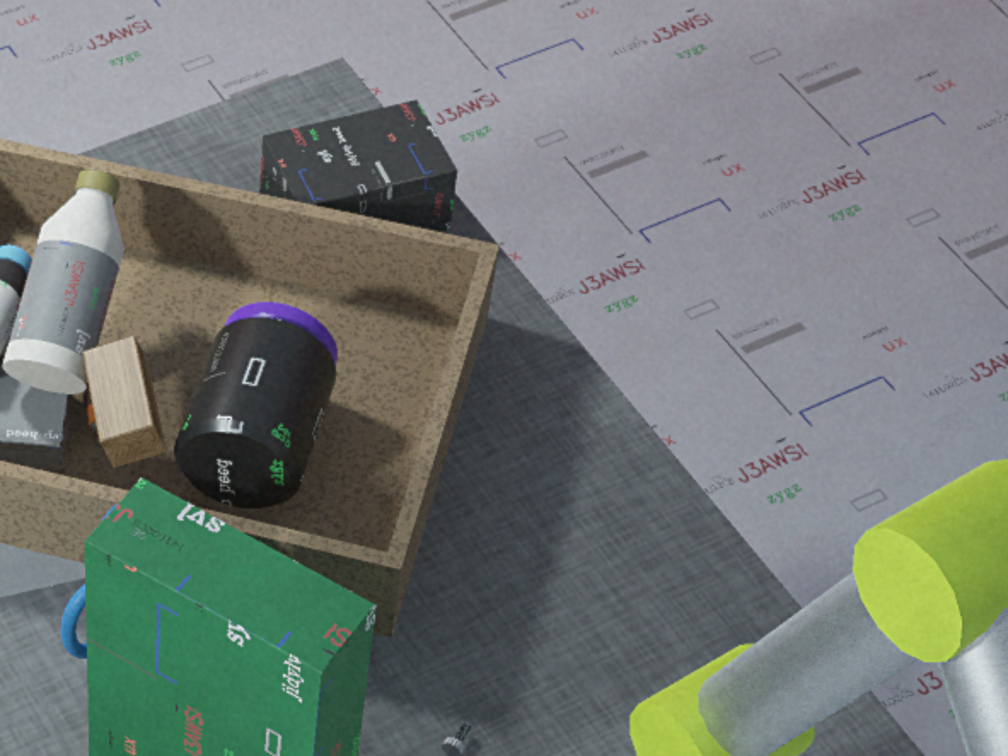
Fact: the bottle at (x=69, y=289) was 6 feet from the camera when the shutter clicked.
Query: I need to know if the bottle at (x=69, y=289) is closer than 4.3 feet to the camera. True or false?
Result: False.
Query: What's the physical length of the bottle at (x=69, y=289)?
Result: 0.5 feet.
